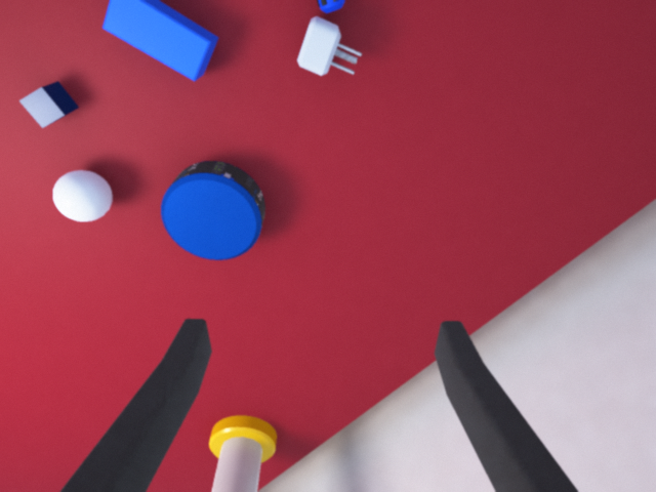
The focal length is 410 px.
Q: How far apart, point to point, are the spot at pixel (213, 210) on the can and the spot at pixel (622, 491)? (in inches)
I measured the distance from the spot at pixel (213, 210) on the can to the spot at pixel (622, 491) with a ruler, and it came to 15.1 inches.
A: 15.1
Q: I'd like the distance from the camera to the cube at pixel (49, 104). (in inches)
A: 11.3
